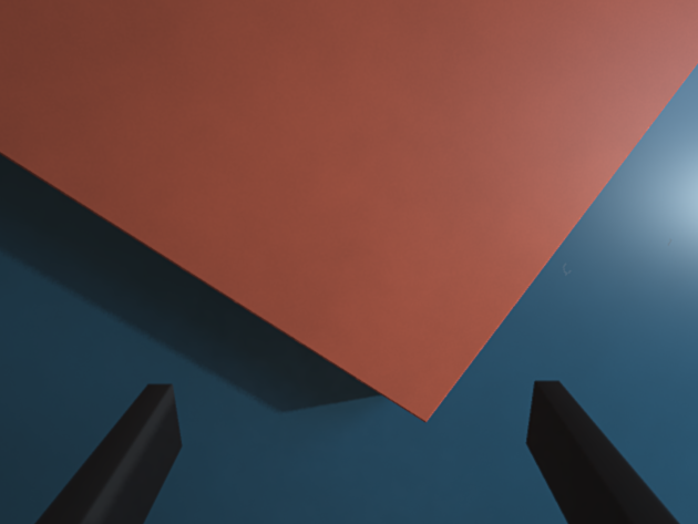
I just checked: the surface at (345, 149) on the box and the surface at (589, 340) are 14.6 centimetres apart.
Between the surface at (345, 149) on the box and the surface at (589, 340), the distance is 14.6 centimetres.
